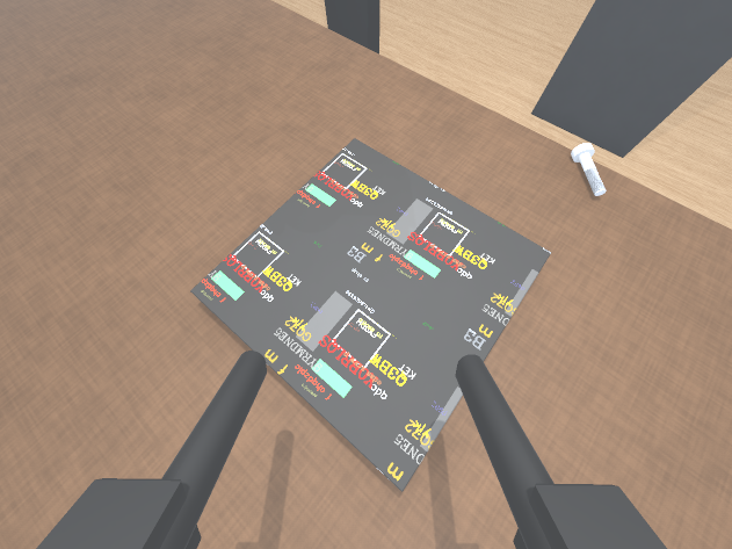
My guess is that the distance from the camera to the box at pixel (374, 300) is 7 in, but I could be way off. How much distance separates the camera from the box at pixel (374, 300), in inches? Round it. 9 in.
